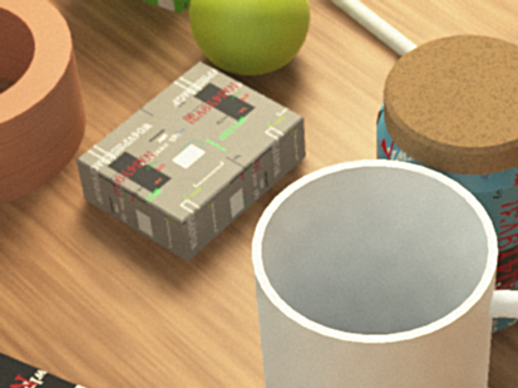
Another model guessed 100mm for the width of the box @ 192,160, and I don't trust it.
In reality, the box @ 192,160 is 89mm wide.
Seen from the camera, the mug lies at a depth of 668mm.
